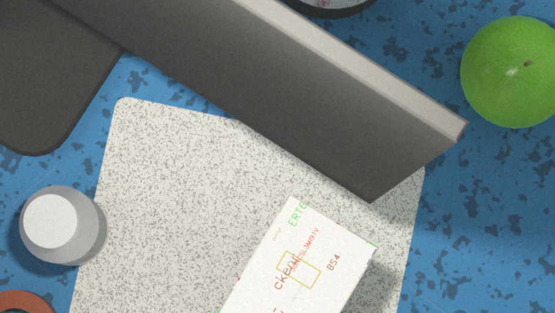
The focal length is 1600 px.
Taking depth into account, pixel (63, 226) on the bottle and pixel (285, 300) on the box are 13.5 cm apart.
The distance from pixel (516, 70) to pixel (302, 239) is 19.5 cm.
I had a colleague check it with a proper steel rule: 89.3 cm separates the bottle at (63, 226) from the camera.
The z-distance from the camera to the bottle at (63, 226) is 89.3 cm.
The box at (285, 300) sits 85.4 cm from the camera.
